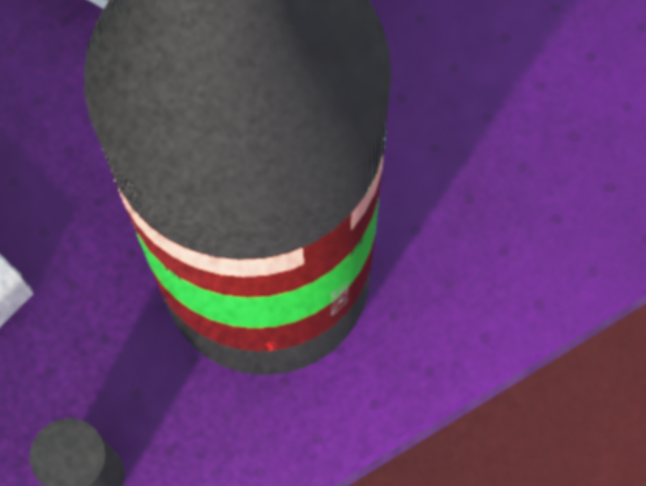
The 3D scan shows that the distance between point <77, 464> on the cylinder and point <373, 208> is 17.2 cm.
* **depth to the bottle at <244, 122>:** 43.8 cm.
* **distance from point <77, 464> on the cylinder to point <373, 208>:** 17.2 cm.
